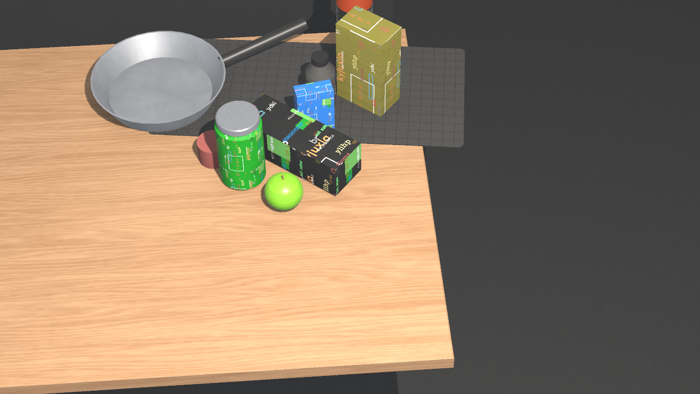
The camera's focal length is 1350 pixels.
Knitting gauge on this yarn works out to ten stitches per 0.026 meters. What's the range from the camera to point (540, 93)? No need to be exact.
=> Around 3.6 meters.
